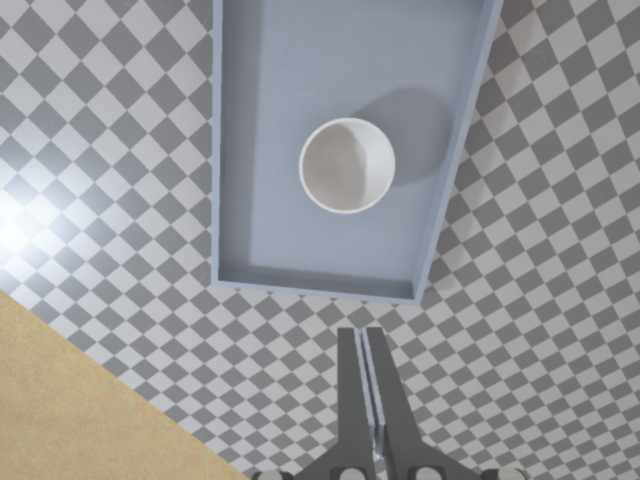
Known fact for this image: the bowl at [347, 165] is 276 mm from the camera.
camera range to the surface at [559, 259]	317 mm
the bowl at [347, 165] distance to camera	276 mm
